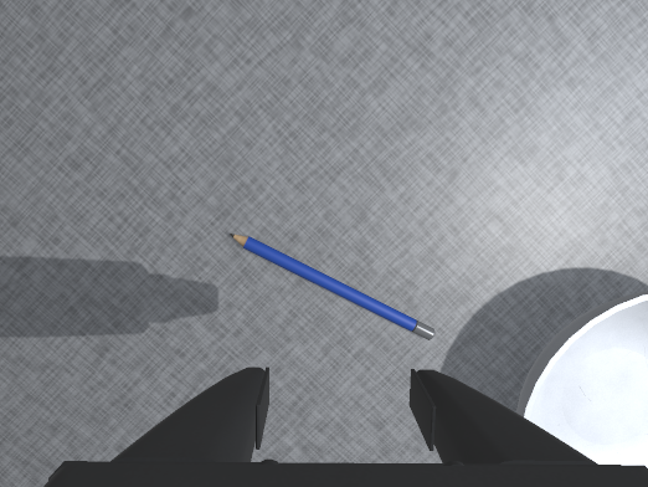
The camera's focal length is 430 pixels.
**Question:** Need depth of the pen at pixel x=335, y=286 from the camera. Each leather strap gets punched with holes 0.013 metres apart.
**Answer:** 0.244 metres

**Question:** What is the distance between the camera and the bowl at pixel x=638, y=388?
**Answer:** 0.26 metres

